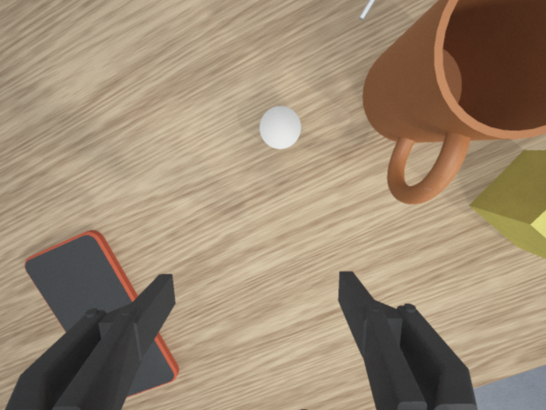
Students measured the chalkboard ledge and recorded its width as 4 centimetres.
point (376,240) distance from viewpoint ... 21 centimetres.
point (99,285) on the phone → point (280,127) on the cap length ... 19 centimetres.
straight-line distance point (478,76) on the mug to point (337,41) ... 8.9 centimetres.
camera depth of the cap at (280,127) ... 18.1 centimetres.
